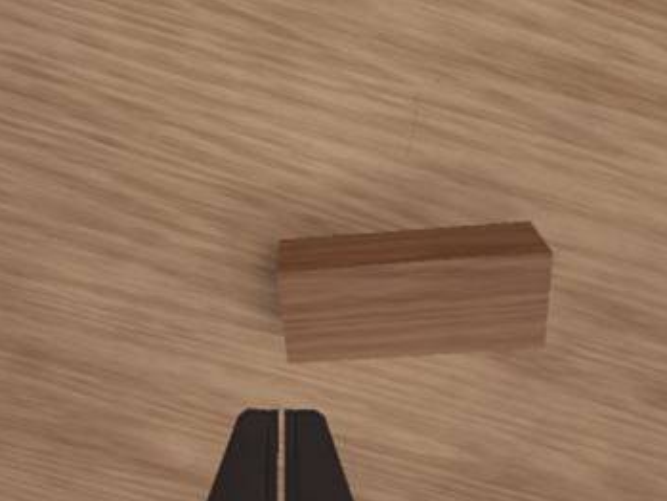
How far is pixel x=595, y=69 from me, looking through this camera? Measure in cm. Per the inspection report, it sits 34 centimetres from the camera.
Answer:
34
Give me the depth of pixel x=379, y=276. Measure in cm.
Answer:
34.5
